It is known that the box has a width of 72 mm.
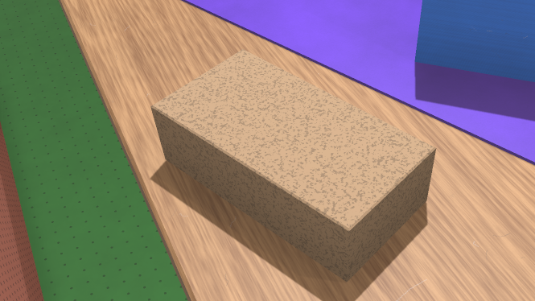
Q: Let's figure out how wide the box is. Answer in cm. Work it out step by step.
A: Physical span = 7.2 cm, as given
Answer: 7.2 cm
